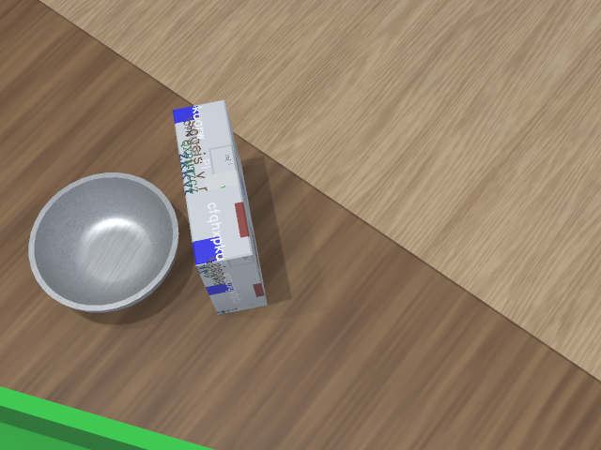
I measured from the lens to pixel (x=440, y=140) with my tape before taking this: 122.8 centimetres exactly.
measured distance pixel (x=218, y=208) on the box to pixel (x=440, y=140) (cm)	85.6
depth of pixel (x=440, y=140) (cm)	122.8
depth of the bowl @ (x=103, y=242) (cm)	48.5
